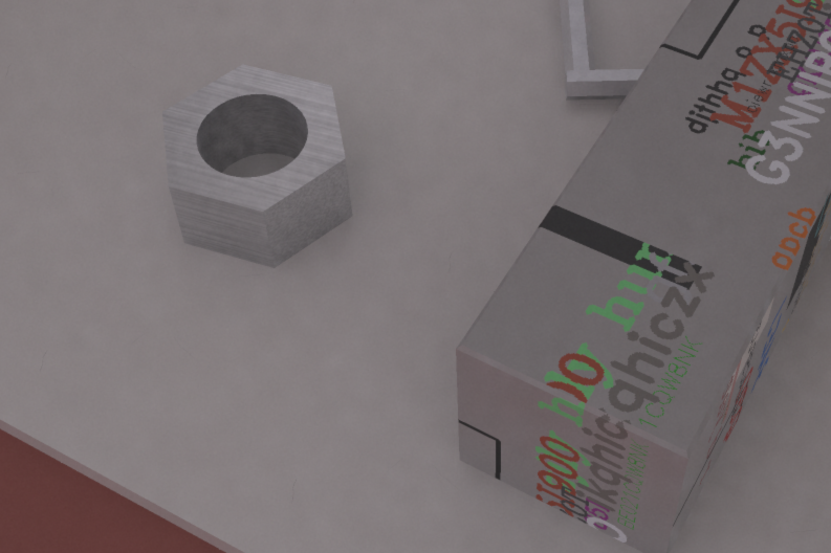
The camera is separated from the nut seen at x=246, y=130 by 32.3cm.
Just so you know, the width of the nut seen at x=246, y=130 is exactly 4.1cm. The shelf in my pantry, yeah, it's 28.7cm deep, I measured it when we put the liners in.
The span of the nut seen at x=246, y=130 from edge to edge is 4.1cm.
